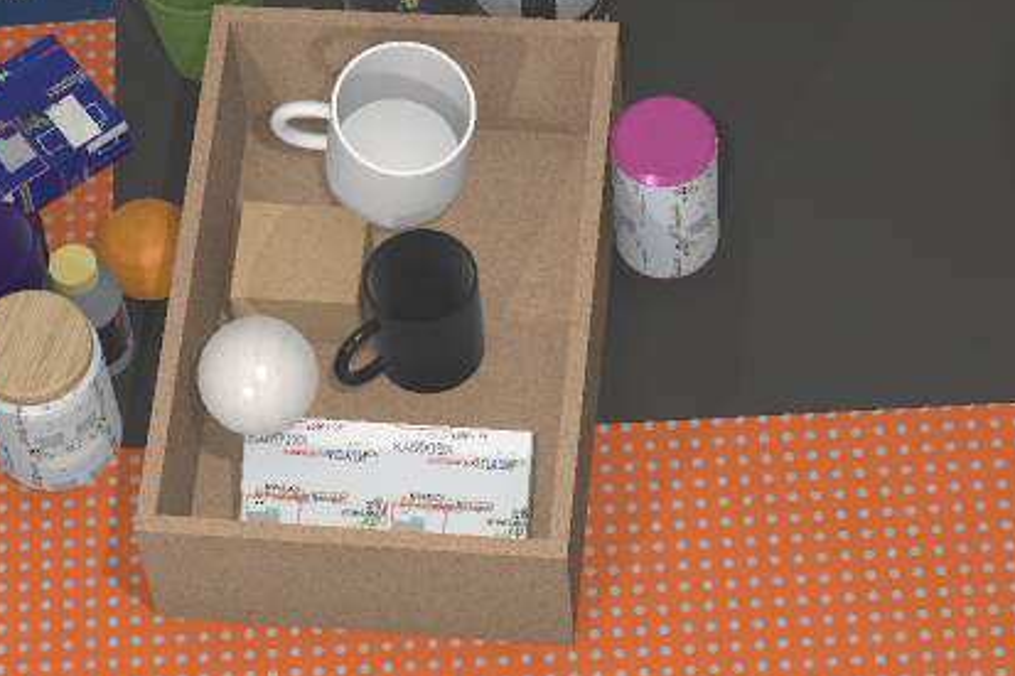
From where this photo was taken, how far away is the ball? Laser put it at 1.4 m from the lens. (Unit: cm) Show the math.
Distance = 140.0 cm (your figure)
So the depth is 140.0 cm.
